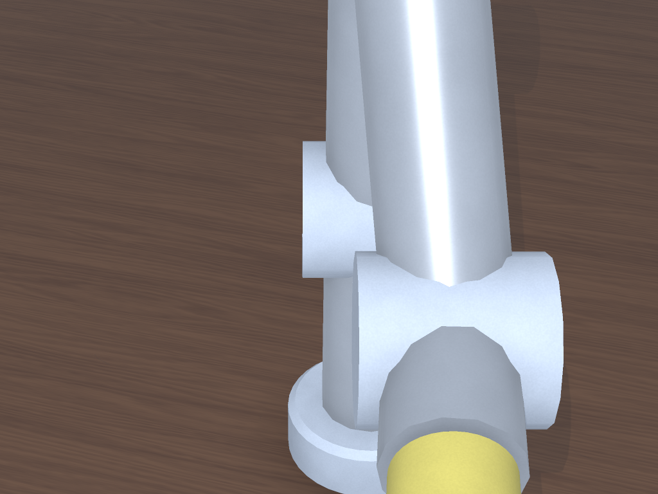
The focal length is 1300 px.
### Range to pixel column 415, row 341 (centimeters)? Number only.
47.6

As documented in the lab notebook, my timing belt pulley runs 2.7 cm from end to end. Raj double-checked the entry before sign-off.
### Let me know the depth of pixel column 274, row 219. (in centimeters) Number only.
94.4

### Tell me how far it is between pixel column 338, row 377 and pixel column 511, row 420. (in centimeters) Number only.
25.7

